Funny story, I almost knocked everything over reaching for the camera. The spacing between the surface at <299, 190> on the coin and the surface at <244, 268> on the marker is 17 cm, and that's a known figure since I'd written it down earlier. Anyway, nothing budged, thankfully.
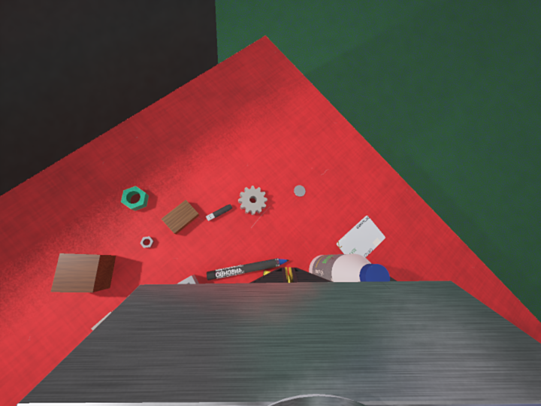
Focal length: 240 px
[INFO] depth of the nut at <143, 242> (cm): 37
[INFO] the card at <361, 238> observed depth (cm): 44
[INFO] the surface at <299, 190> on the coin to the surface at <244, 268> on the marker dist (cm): 17
